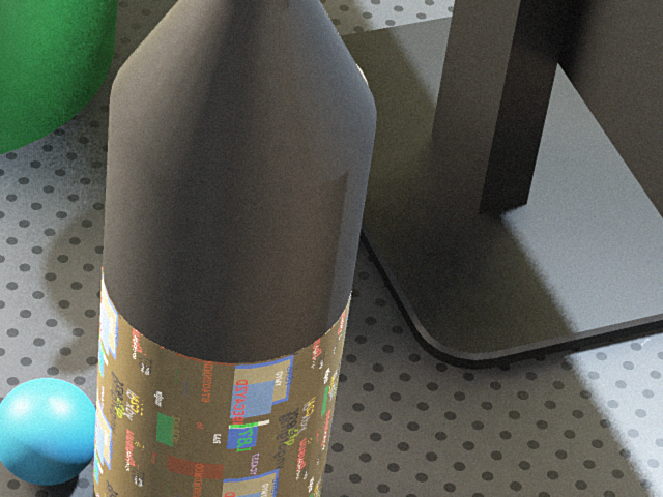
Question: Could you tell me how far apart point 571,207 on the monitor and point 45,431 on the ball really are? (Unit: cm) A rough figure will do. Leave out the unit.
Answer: 29

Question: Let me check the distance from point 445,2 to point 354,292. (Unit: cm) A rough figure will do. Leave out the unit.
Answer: 22

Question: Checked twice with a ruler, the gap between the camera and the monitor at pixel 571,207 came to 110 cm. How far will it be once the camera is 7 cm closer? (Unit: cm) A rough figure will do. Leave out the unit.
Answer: 103

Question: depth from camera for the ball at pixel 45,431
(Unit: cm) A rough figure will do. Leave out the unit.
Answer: 93

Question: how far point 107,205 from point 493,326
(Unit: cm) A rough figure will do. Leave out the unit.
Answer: 28

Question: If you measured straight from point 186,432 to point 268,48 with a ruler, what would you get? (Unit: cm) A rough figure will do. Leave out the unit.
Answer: 16

